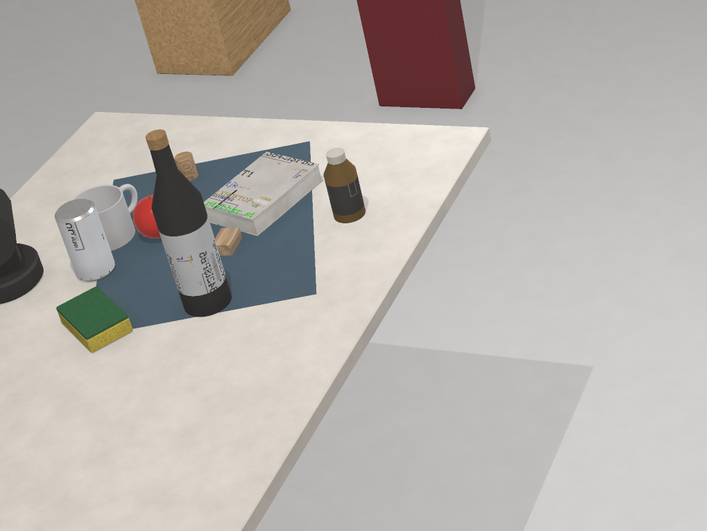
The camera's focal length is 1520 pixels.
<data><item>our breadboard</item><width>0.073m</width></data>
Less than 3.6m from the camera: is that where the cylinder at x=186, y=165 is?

yep

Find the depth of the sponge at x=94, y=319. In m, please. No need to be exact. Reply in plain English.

The distance from the camera to the sponge at x=94, y=319 is 2.3m.

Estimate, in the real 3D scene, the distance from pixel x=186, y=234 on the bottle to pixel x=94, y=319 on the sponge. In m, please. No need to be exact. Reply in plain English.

The straight-line distance between pixel x=186, y=234 on the bottle and pixel x=94, y=319 on the sponge is 0.2m.

